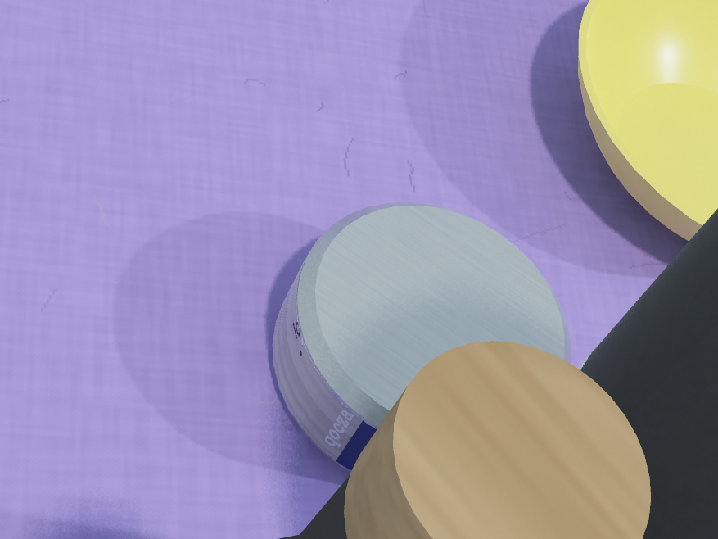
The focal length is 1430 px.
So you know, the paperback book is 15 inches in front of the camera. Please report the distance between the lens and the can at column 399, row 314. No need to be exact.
16 inches.
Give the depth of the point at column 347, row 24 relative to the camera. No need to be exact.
20 inches.
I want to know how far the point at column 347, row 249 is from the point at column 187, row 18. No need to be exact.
5 inches.
